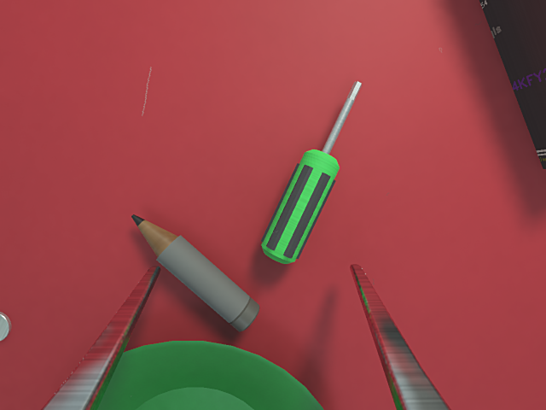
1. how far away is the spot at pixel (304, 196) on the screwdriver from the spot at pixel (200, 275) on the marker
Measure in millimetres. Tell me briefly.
Around 70 millimeters, point to point.
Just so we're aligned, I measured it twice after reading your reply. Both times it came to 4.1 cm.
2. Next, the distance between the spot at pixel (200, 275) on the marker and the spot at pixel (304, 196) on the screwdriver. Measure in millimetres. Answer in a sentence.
That's given as 41 millimeters.
